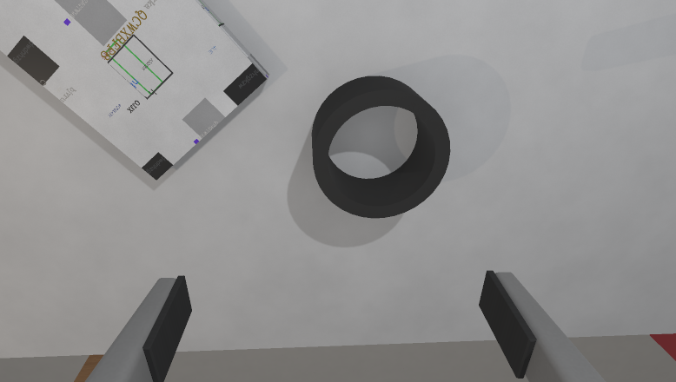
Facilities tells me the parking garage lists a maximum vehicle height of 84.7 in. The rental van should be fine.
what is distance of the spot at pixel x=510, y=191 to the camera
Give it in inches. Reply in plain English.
I'd say 13.7 in.
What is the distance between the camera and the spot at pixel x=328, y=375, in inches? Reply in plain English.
Estimated at 69.4 in.
